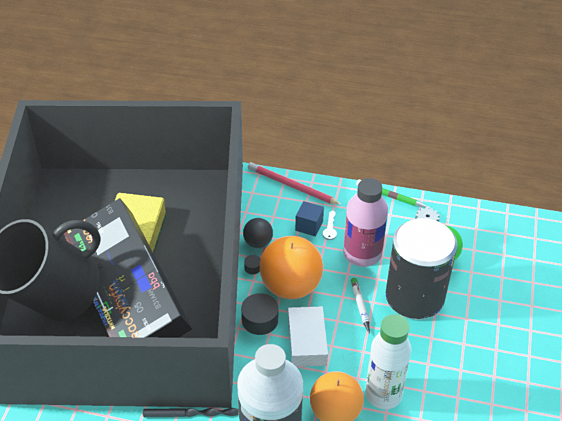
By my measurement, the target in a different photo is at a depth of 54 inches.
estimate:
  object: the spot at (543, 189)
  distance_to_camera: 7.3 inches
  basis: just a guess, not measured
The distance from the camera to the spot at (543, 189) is 87.4 inches.
